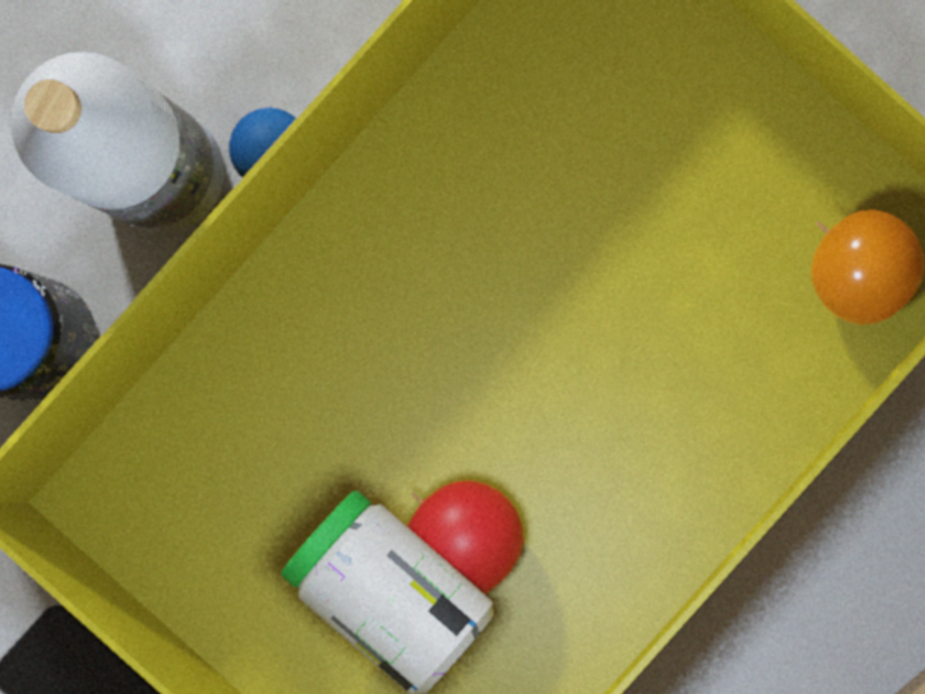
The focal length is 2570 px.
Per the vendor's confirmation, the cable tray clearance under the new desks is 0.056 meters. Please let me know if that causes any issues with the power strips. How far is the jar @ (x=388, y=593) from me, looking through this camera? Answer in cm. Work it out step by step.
Real span ≈ 12.2 cm
Endpoints: (317, 531), (458, 655)
Span in the image = √((458 - 317)² + (655 - 531)²) = 188 px
Distance = focal length × real span / span in the image = 2570 × 12.2 / 188 = 166.8 cm
